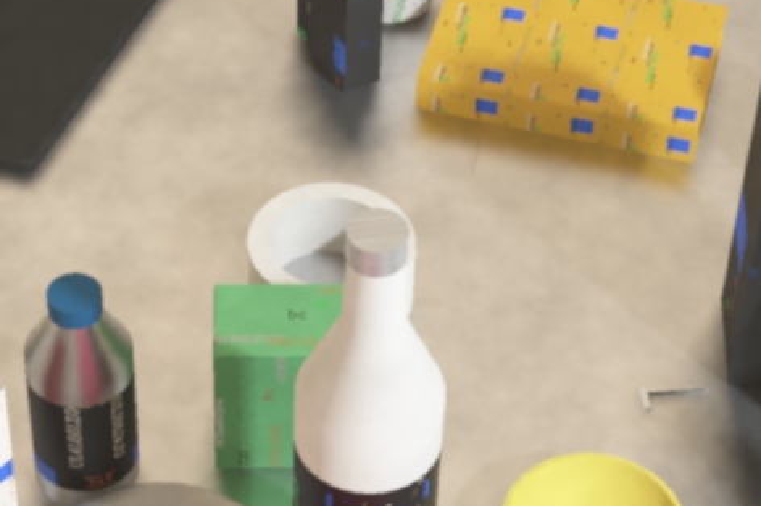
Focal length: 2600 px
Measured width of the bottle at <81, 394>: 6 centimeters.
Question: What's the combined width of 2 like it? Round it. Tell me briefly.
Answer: That would be 12 centimeters.

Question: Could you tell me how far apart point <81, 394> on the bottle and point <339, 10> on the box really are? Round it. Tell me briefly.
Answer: 41 centimeters

